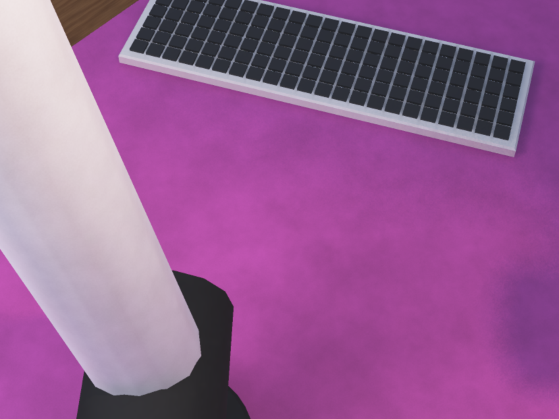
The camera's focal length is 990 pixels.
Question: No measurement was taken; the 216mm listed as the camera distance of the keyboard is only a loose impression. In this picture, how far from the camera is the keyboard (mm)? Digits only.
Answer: 1066

